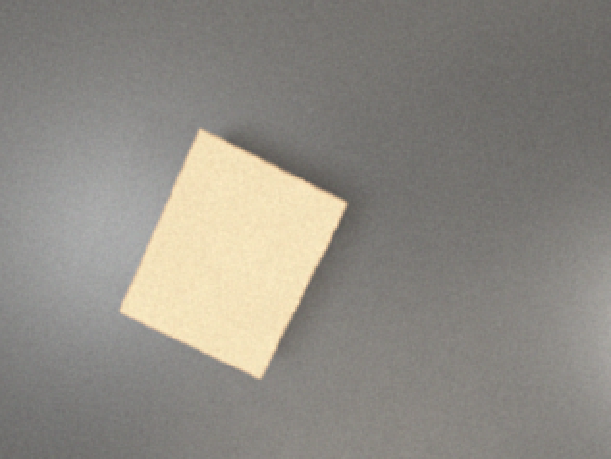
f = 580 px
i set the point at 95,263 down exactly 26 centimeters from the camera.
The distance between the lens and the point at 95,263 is 26 centimeters.
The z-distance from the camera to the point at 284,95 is 25.1 centimeters.
